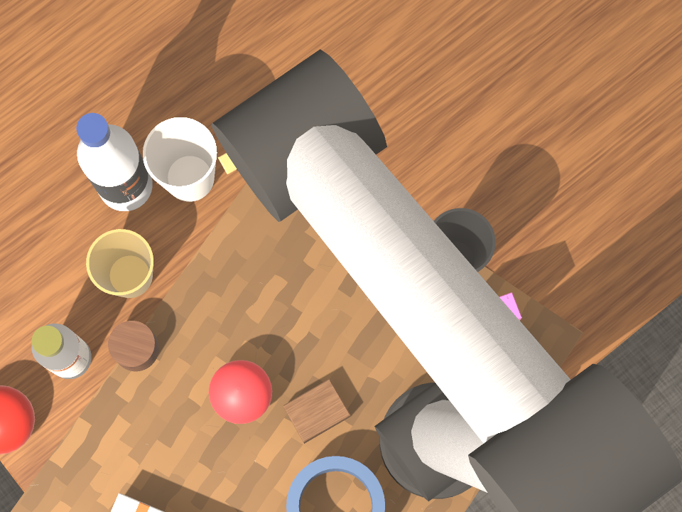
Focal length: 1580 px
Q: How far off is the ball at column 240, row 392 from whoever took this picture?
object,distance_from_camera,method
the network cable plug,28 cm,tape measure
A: Around 163 cm.
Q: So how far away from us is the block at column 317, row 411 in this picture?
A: Around 167 cm.
